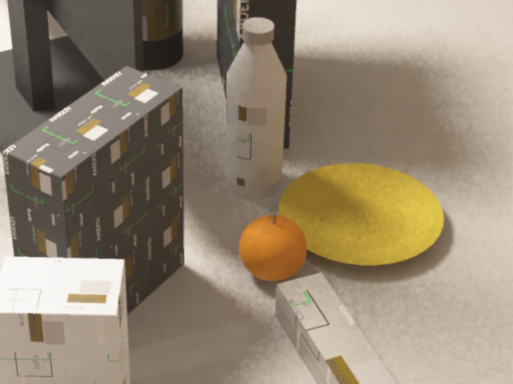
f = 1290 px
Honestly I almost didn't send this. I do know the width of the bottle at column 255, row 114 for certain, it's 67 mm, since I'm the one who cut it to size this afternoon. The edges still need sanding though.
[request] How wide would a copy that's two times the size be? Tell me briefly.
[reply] It works out to 134 mm.
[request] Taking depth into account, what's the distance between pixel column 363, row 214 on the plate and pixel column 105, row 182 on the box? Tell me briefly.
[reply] Straight line: 387 mm.
